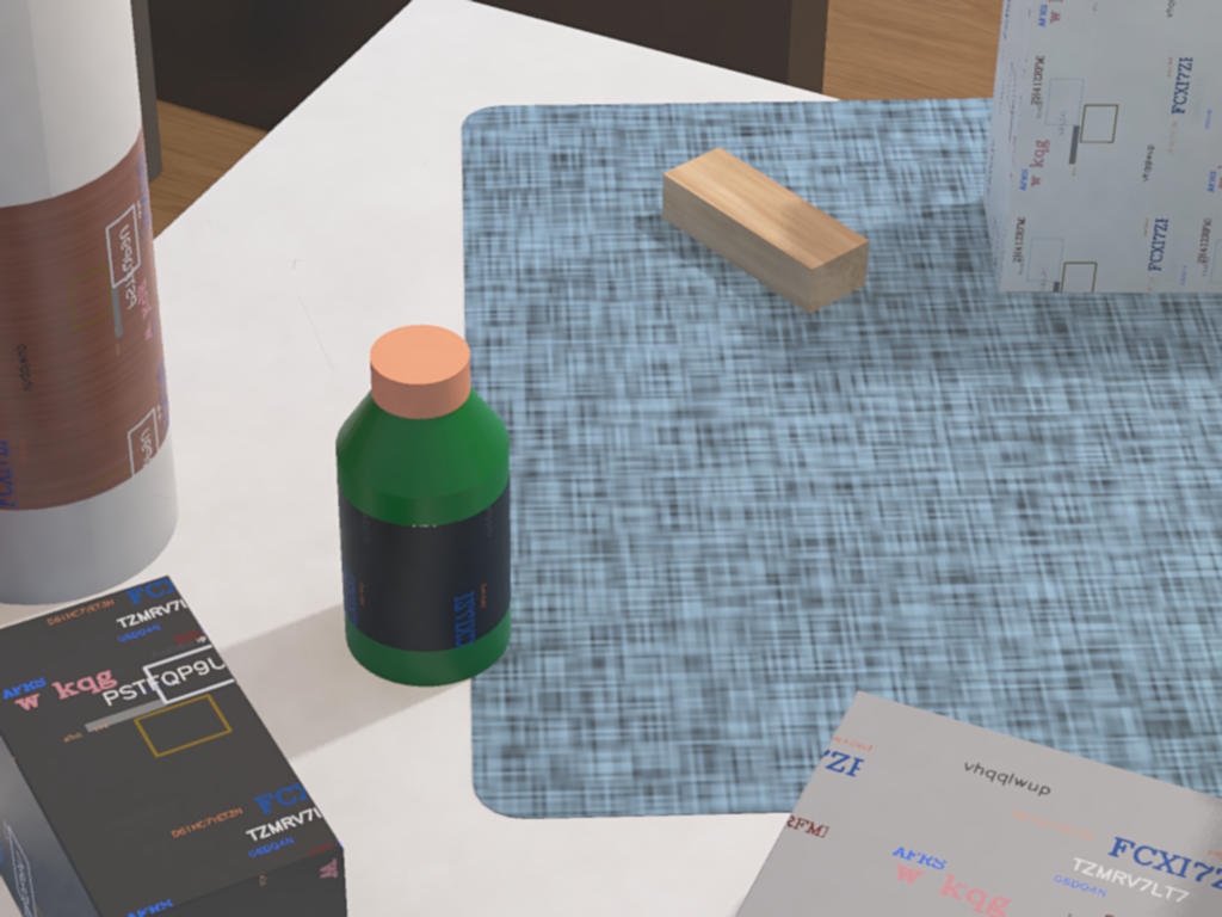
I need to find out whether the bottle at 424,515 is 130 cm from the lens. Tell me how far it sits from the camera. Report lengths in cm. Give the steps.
Real size: about 5.3 cm
Edges: (338, 508), (510, 504)
Size in the image = sqrt((510 - 338)^2 + (508 - 504)^2) = 172 px
Focal length: about 3090 px
Distance from the camera = focal length * real size / size in the image = 3090 * 5.3 / 172 = 95.2 cm
